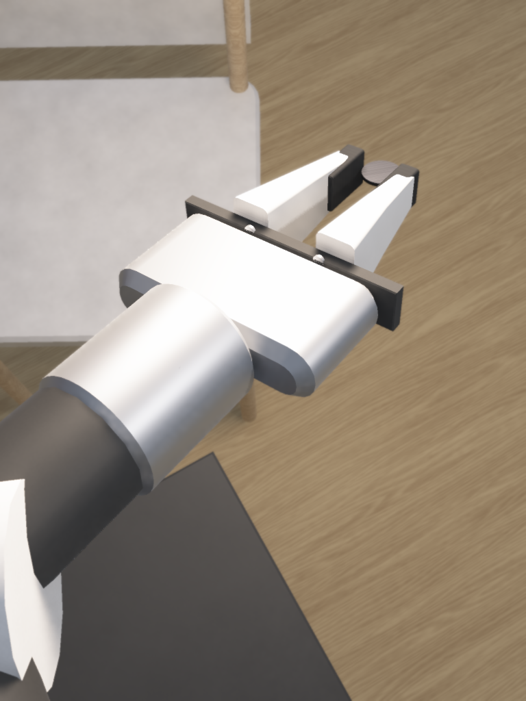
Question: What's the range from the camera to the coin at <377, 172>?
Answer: 15.2 inches.

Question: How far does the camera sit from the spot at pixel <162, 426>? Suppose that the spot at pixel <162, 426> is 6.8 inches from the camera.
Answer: 6.8 inches.

